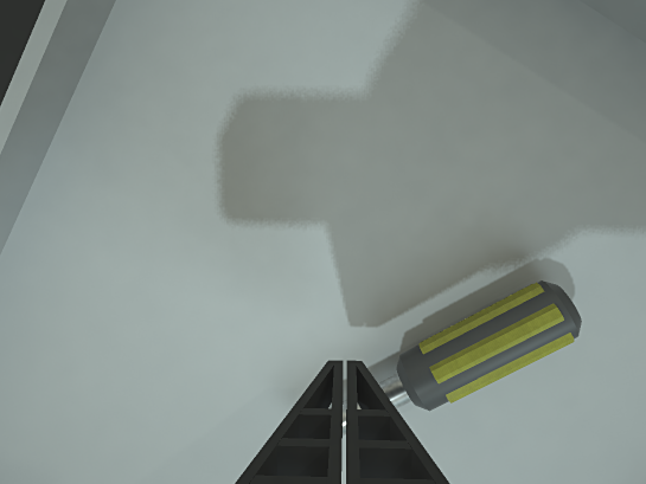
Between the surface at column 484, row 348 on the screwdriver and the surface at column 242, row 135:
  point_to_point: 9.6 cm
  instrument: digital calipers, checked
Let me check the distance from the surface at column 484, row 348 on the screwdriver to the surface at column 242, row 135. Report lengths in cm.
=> 9.6
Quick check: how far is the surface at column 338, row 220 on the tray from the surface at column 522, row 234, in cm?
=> 5.8
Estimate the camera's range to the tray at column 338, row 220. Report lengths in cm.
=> 15.2
